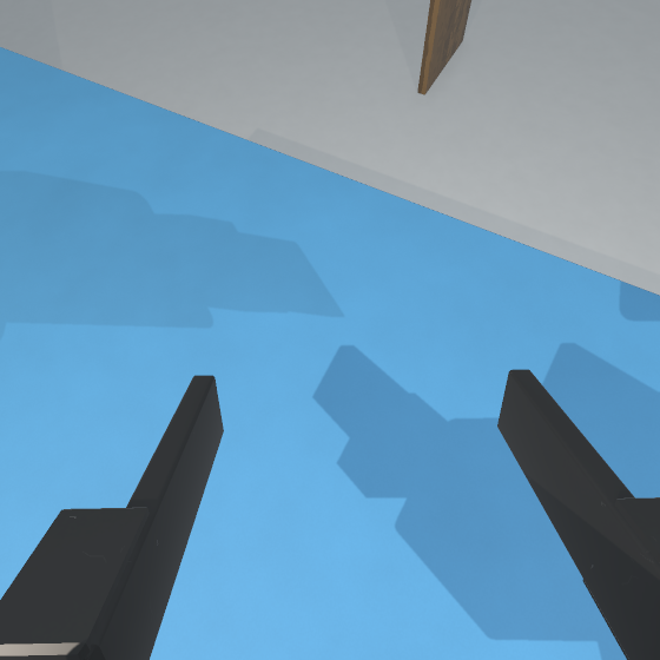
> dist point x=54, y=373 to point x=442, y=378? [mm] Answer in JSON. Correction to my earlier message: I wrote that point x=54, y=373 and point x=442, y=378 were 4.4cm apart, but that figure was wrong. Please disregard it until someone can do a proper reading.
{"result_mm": 186}
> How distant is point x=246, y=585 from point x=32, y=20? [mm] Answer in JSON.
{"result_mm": 2803}
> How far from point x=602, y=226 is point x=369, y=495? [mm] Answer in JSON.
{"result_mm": 1444}
